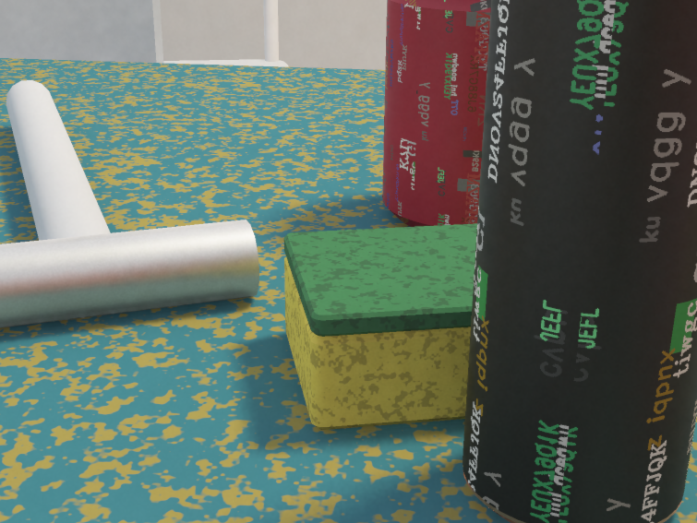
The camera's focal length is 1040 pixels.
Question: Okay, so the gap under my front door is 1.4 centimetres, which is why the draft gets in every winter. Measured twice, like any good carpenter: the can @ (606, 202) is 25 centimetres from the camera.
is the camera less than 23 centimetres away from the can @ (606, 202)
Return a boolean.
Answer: False

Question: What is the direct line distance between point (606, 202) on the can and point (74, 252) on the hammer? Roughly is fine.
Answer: Around 24 centimetres.

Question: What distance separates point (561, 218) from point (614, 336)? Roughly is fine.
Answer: Around 3 centimetres.

